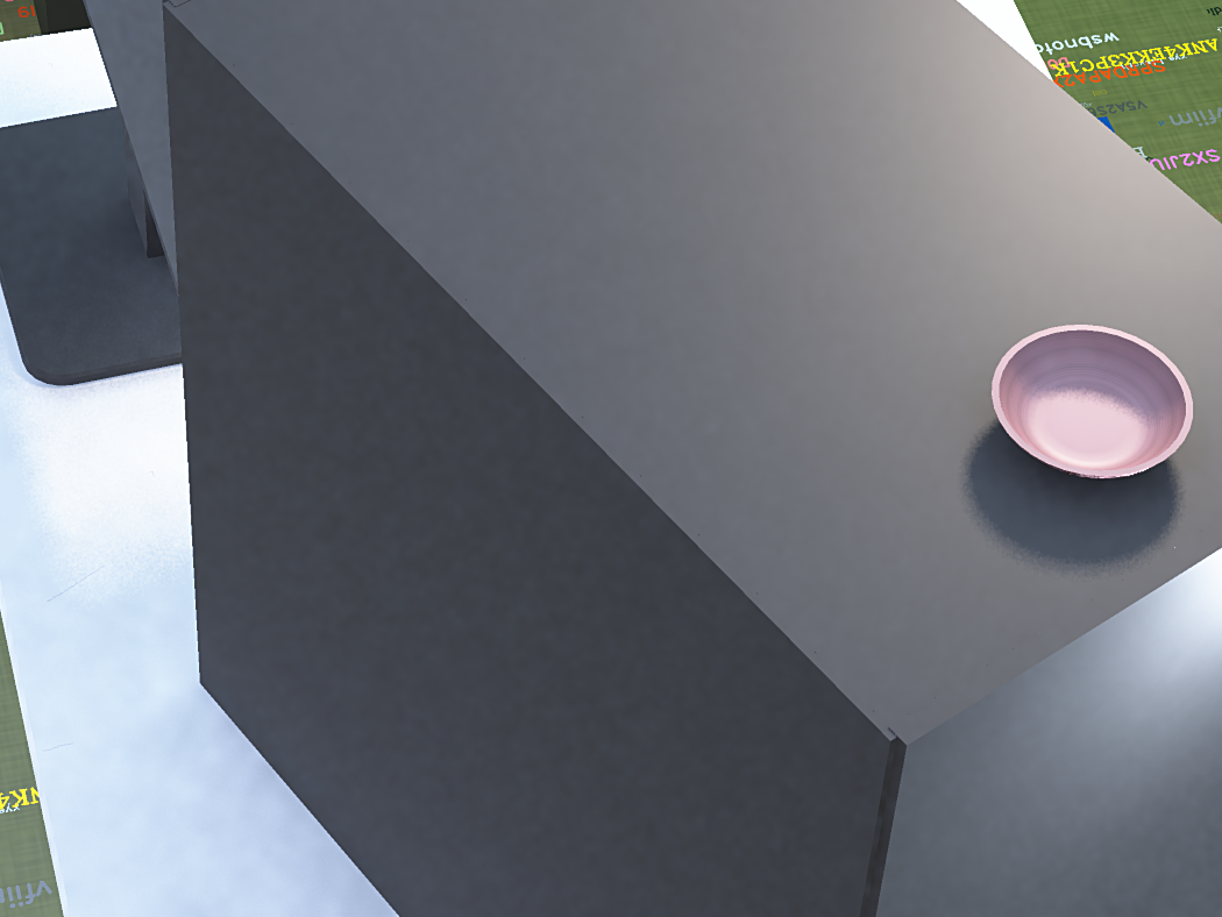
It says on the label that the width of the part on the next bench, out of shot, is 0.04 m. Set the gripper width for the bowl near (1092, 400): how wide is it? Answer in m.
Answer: 0.08
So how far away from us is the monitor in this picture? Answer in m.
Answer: 2.37
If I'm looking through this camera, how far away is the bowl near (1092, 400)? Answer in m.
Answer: 1.58
